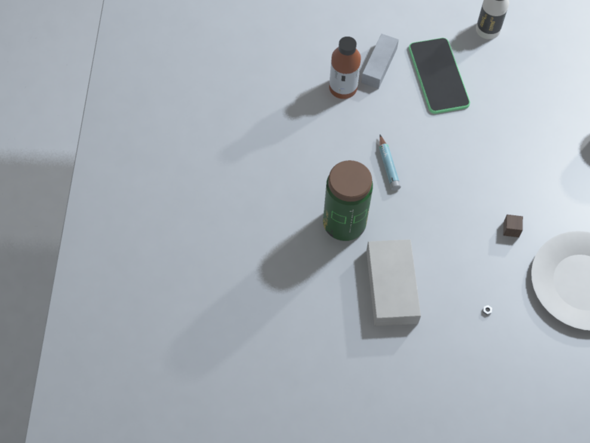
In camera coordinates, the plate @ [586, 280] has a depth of 1.6 m.
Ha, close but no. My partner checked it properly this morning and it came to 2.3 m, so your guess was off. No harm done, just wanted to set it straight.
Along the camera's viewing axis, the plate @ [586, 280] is 2.3 m out.
